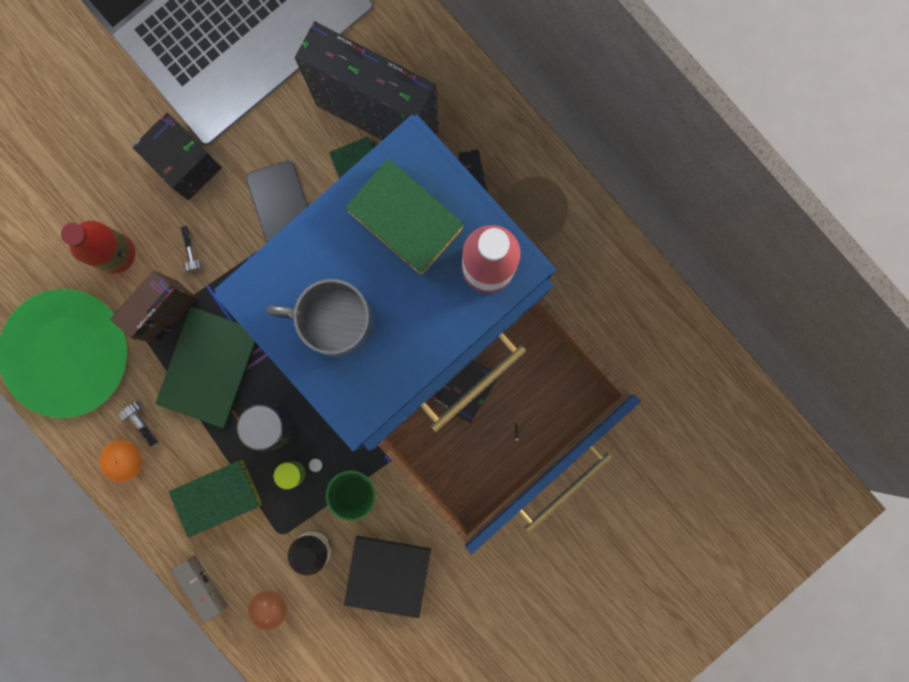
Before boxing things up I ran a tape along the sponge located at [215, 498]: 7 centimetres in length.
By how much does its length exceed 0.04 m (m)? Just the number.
0.03
